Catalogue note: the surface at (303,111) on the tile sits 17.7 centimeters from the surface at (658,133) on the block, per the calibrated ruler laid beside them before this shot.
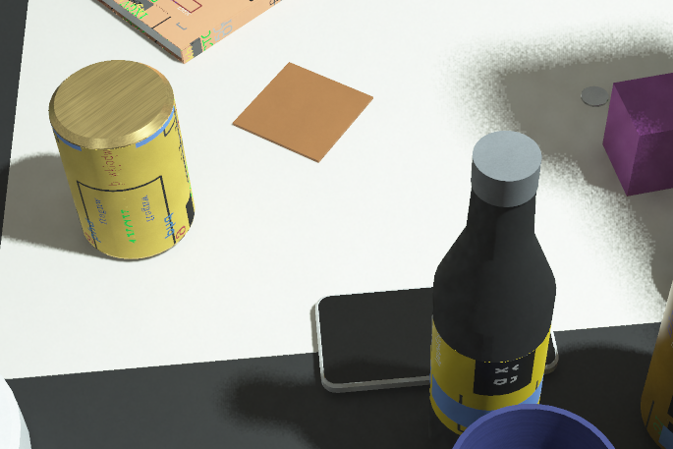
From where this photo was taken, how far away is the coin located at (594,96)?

The camera is 64.6 centimeters from the coin located at (594,96).

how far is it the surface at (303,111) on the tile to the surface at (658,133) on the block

17.7 centimeters, as you mentioned.

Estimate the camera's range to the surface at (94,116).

54 centimeters from the camera.

